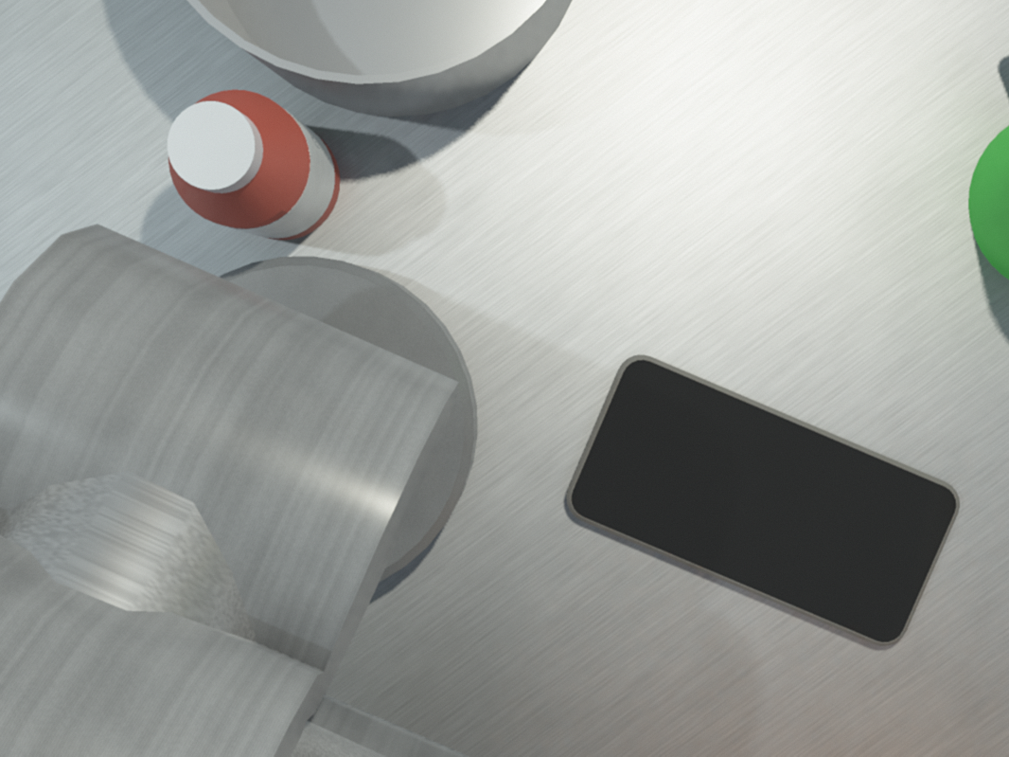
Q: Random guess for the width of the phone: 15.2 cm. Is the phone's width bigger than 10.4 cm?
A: no
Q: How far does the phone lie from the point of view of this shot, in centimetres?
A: 57.6 cm
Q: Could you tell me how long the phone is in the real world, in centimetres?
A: 15.9 cm
